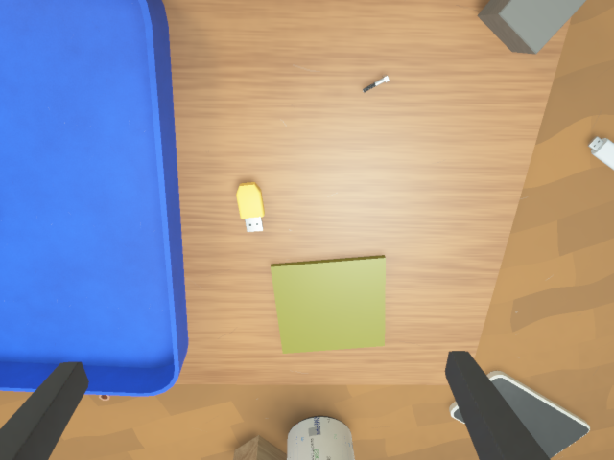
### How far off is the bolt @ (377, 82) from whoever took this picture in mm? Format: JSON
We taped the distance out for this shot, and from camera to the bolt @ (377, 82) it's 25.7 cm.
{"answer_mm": 257}

